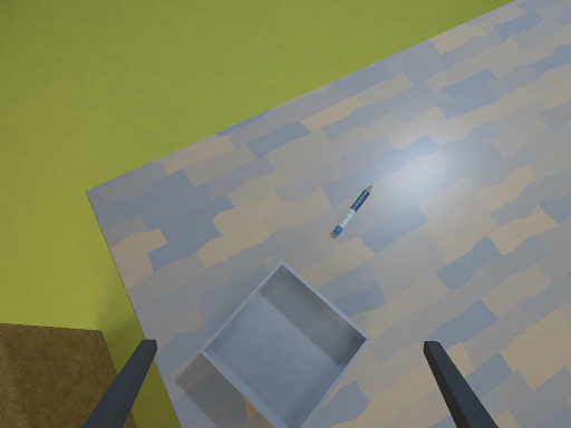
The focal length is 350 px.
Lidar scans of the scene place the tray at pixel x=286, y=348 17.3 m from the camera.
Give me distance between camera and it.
Roughly 17.3 inches. The 17.3 m figure must have the wrong number or unit.

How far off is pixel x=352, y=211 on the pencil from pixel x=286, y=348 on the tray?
approximately 8.1 inches

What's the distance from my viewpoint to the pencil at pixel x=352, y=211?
approximately 19.7 inches

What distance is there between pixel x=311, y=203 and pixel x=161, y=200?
approximately 8.6 inches

